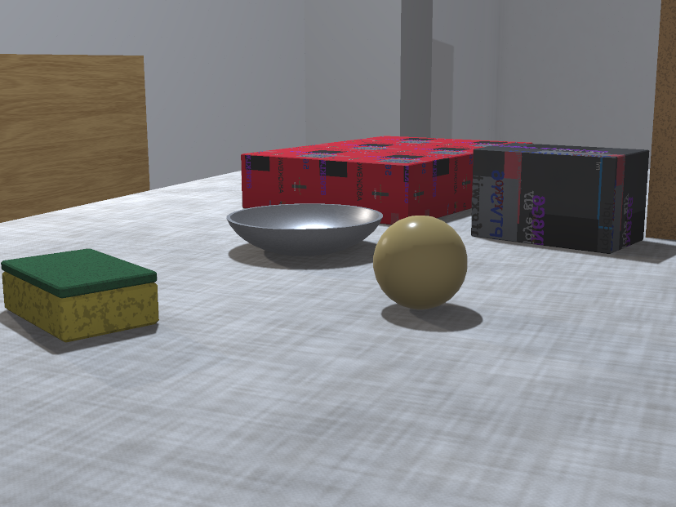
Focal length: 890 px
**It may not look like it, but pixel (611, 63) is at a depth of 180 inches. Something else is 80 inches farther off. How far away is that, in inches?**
260 inches

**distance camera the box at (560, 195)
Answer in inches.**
approx. 28 inches

